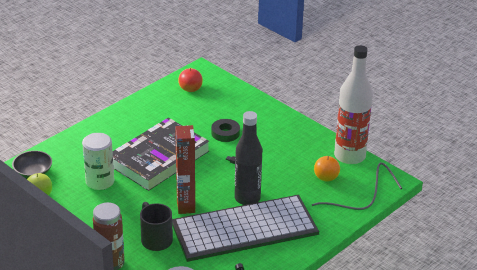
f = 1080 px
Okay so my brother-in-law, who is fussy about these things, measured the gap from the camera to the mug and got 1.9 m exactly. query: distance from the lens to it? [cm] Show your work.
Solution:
Distance from the camera ≈ 190.0 cm, as given
No estimate is needed, so the answer is 190.0 cm.
